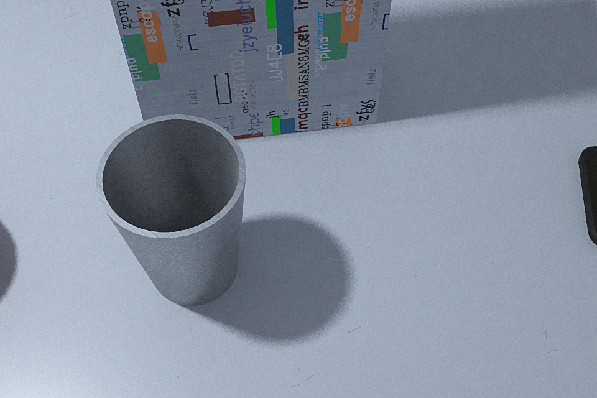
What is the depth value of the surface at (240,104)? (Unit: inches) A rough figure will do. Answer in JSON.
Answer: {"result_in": 18}
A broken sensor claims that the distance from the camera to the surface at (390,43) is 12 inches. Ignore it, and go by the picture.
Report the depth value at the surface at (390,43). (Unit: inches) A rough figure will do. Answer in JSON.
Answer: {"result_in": 21}
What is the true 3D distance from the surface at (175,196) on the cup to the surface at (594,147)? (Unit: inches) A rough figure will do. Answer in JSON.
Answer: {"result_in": 10}
